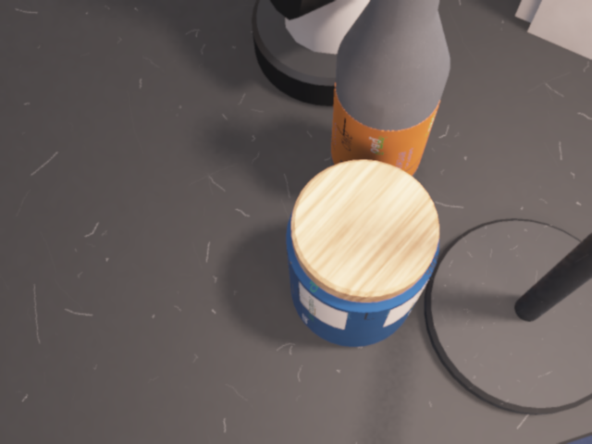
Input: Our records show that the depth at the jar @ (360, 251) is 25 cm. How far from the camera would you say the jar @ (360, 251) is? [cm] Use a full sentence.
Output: The camera sees the jar @ (360, 251) at a depth of 25 cm.
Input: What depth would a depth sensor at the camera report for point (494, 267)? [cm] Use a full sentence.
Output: The distance from the camera to point (494, 267) is 32.7 cm.
